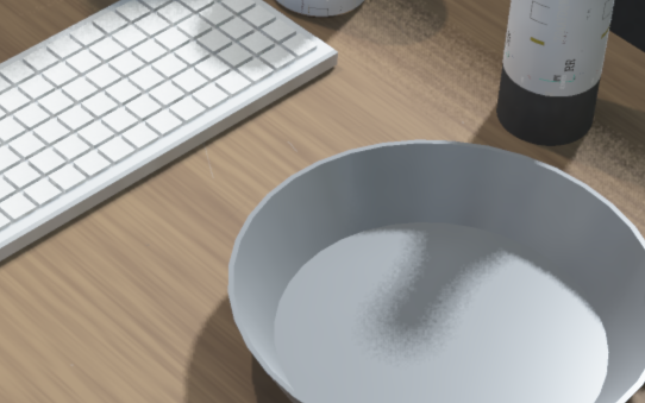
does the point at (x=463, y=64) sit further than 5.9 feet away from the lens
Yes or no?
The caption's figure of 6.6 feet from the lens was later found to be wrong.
no
